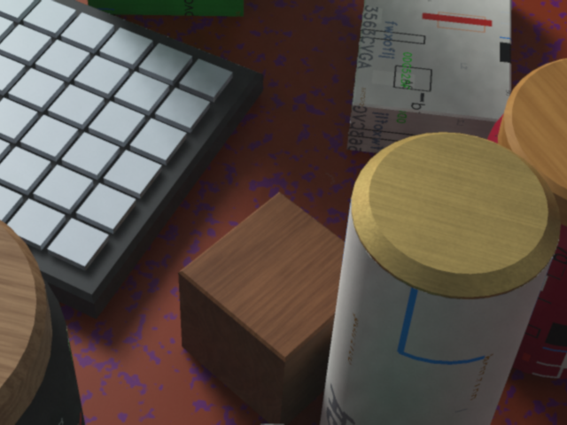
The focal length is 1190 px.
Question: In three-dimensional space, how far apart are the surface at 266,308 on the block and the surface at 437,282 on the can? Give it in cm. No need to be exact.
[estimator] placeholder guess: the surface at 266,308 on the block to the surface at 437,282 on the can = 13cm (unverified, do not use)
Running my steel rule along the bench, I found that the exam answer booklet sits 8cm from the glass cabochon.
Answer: 10

